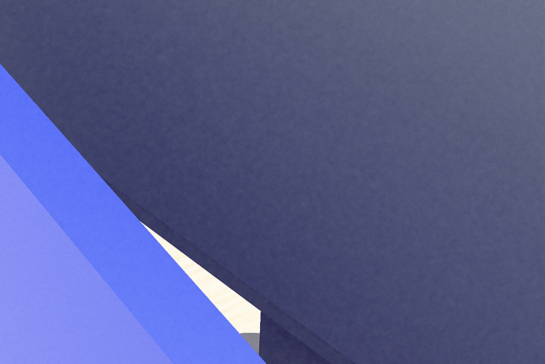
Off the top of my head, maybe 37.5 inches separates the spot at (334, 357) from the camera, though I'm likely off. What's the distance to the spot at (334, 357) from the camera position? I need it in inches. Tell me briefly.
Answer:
About 25.5 inches.
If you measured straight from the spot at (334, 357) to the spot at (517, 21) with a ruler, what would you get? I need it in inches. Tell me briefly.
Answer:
About 8.5 inches.
